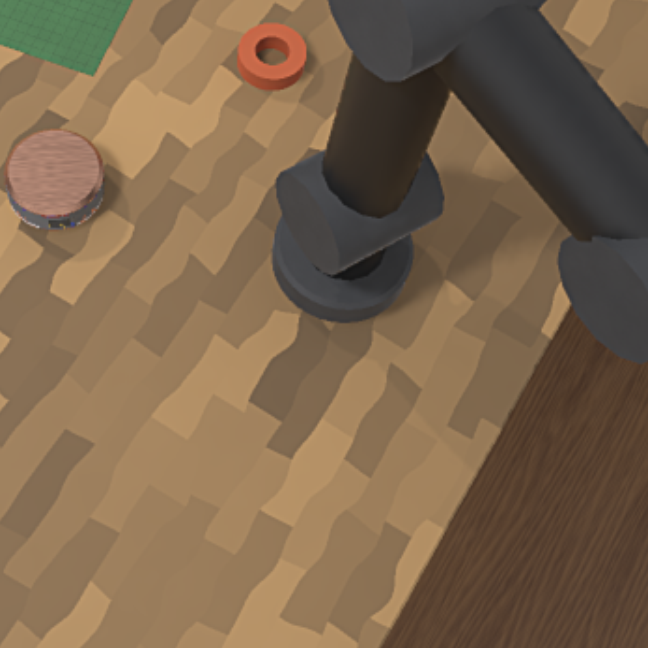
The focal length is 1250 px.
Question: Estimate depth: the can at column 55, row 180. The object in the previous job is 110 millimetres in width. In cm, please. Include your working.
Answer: Real span ≈ 8.4 cm
Edge pixels: (4, 179), (103, 179)
Span in pixels = 103 − 4 = 99 px
Depth = focal length × real span ÷ span in pixels = 1250 × 8.4 ÷ 99 = 106.1 cm
